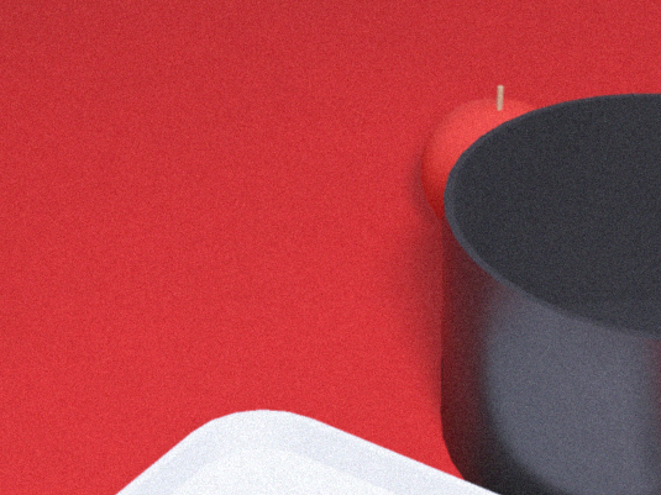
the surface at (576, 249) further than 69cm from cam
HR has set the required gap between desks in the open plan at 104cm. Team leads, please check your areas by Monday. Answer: Yes.
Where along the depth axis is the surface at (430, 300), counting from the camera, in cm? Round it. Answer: 86cm.
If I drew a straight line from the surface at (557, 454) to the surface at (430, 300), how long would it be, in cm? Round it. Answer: 16cm.
